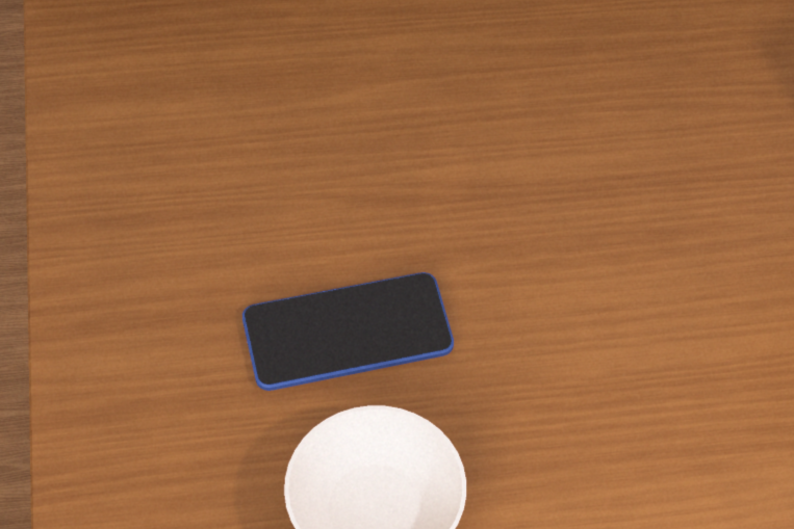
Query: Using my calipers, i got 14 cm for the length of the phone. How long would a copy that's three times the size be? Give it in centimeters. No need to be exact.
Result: It works out to 42 cm.
